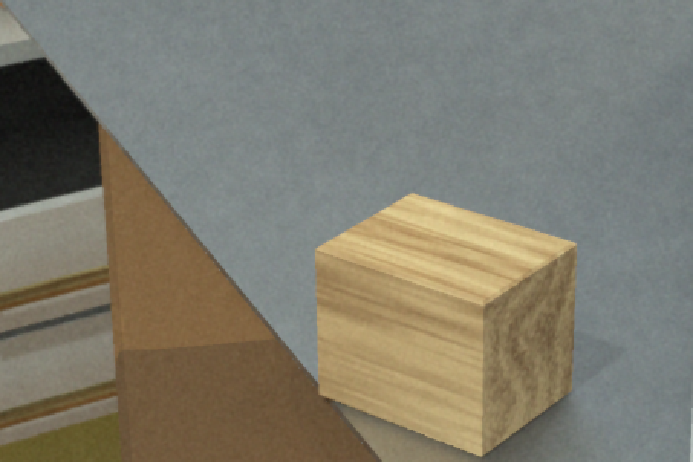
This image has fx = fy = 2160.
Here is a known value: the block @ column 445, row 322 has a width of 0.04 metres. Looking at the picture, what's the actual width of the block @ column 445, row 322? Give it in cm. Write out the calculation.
Physical size = 4.0 cm (as stated)
Answer: 4.0 cm
